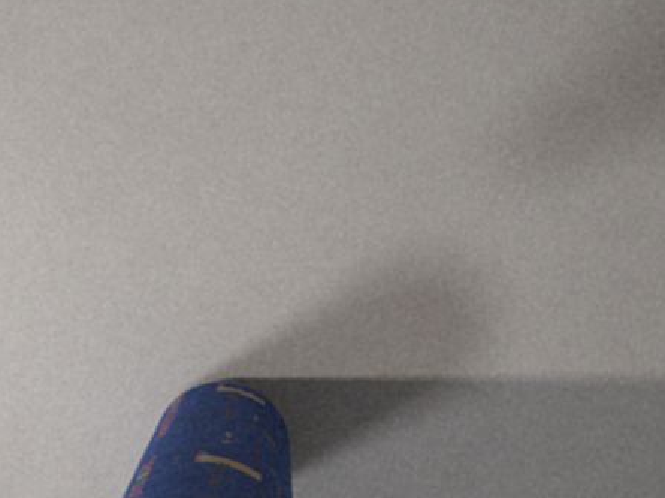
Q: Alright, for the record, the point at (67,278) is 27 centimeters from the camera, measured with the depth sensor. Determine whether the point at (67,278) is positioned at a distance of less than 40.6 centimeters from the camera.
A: Yes.
